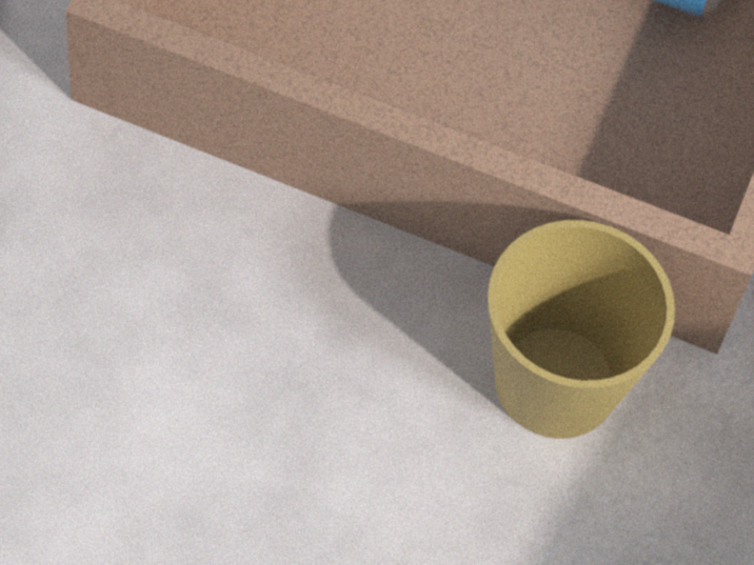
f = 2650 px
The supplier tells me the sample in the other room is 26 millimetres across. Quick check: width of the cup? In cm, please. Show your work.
Depth ≈ 103.5 cm
Endpoints: (496, 264), (637, 381)
Span in pixels = √((637 - 496)² + (381 - 264)²) = 183 px
Real span = depth · span in pixels / focal length = 103.5 · 183 / 2650 = 7.1 cm
